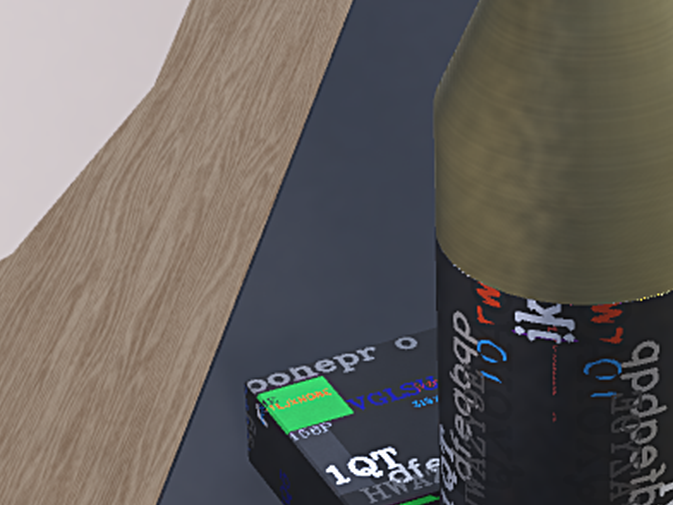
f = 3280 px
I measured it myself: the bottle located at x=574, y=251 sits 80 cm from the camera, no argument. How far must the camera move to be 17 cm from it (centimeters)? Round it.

63 cm.

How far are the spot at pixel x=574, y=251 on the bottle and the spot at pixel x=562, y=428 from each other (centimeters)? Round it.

5 cm.

